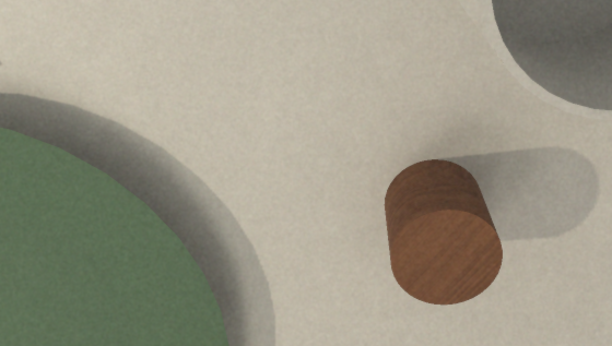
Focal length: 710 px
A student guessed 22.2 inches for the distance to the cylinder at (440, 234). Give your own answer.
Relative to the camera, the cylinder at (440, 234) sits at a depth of 10.8 inches.
